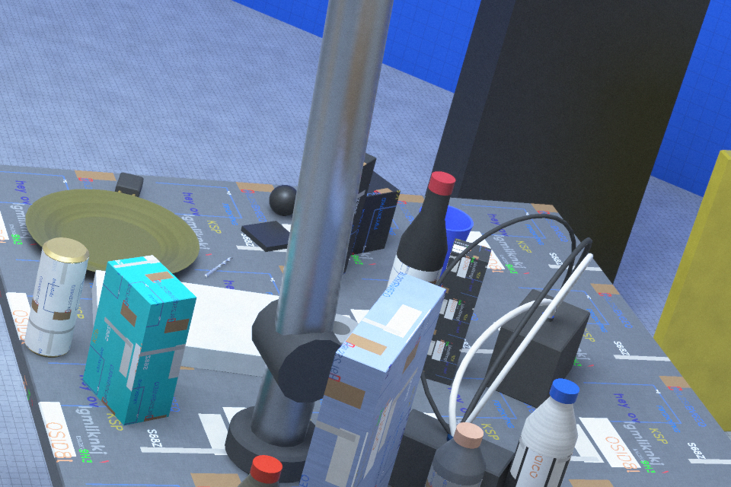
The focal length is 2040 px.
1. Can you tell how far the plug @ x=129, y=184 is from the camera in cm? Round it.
273 cm from the camera.
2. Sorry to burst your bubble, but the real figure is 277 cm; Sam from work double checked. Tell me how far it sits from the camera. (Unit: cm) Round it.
277 cm.
